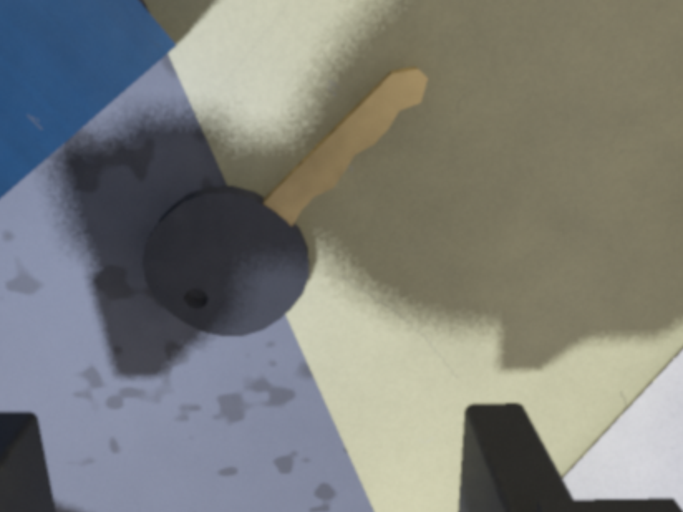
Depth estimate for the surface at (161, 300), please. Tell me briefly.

Roughly 9.7 centimeters from the viewpoint.

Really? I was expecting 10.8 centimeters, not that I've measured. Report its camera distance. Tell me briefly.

9.7 centimeters, roughly.

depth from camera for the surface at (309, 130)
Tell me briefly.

8.7 centimeters.

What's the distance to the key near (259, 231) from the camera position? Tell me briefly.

Roughly 9.1 centimeters from the viewpoint.

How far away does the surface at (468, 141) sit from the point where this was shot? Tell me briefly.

8.9 centimeters from the camera.

